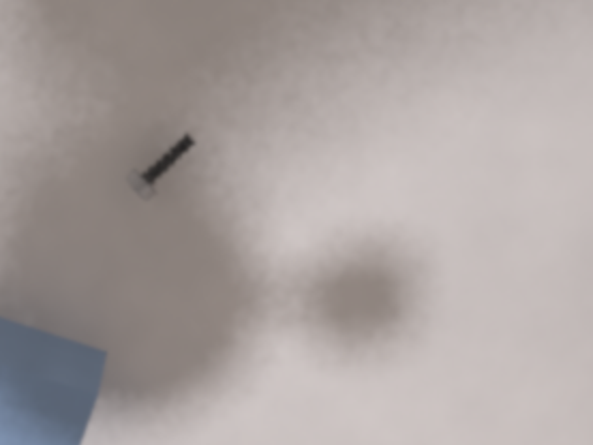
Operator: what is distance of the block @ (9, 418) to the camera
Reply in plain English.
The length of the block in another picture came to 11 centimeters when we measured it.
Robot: The distance from the camera to the block @ (9, 418) is 24.5 centimeters.
